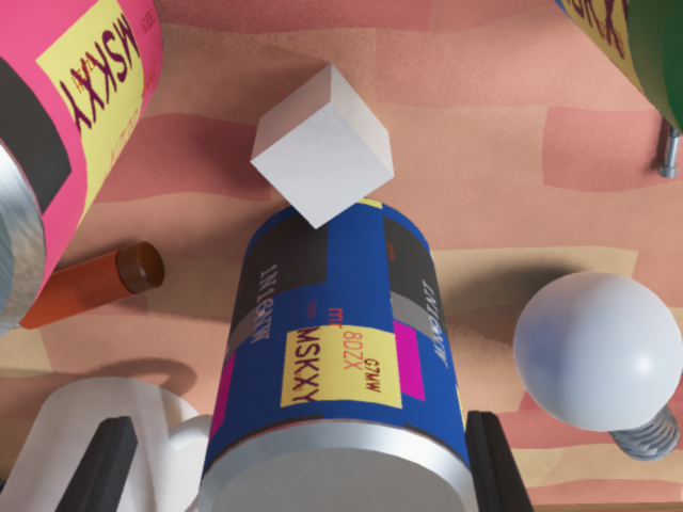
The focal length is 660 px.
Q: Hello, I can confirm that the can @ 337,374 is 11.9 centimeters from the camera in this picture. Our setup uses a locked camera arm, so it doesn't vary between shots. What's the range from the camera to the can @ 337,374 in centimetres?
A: 11.9 centimeters
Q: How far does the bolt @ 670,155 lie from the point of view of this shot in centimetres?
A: about 16.3 centimeters
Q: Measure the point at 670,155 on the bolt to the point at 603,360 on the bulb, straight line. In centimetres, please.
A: about 5.4 centimeters
